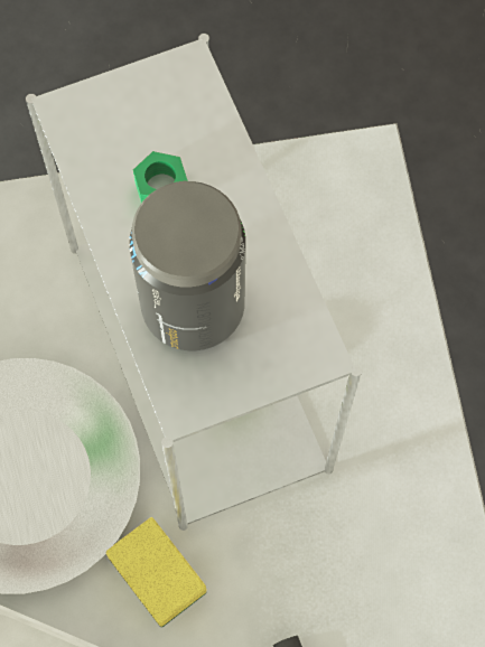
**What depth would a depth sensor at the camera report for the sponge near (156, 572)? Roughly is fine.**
1.11 meters

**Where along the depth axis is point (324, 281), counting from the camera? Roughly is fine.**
1.26 meters

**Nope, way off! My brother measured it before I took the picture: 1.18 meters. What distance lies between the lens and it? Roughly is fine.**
1.18 meters

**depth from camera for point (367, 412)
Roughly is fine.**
1.13 meters

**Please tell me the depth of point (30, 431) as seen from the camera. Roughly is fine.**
1.12 meters

